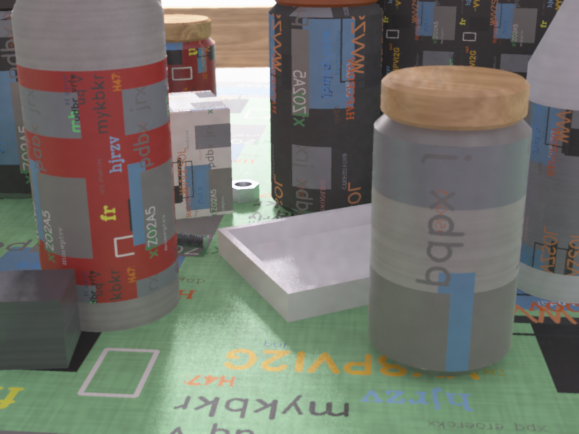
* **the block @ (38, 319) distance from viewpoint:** 34.8 cm
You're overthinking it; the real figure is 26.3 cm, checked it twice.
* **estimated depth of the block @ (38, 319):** 26.3 cm
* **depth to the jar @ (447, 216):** 24 cm
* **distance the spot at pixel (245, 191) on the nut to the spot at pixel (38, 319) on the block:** 17.3 cm
